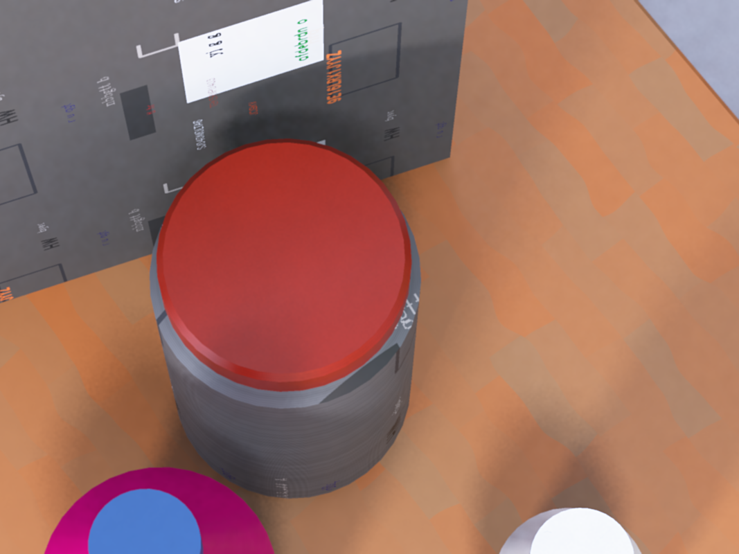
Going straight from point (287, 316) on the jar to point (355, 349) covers 2.2 centimetres.
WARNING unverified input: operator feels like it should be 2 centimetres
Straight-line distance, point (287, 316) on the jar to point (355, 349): 2.2 centimetres.
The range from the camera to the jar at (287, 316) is 77.5 centimetres.
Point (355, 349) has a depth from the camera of 77.2 centimetres.
